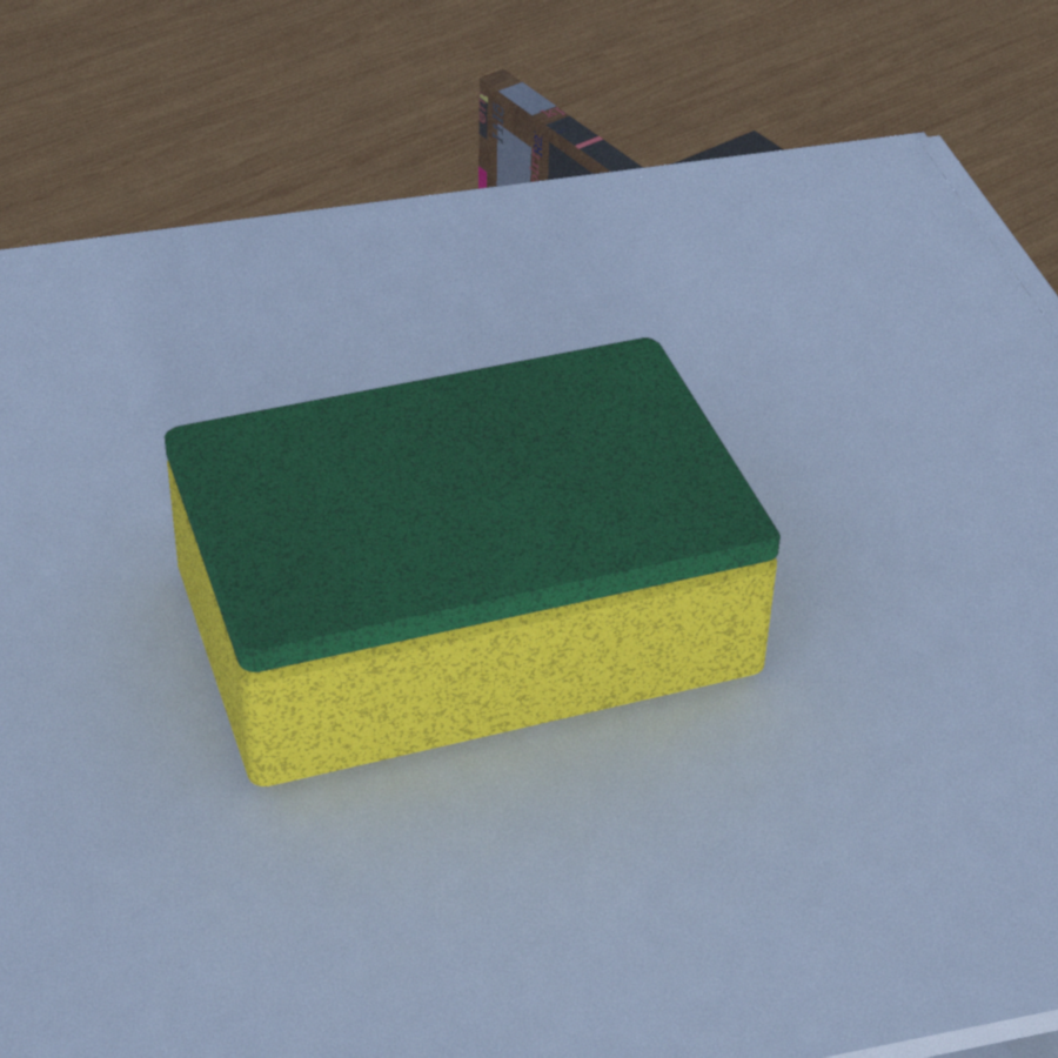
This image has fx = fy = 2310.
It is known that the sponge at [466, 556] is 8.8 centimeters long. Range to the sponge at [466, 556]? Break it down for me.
True span ≈ 8.8 cm (as stated)
Endpoints: (193, 613), (749, 485)
Span in pixels = sqrt((749 - 193)^2 + (613 - 485)^2) = 571 px
Distance from the camera = focal length * true span / span in pixels = 2310 * 8.8 / 571 = 35.6 cm
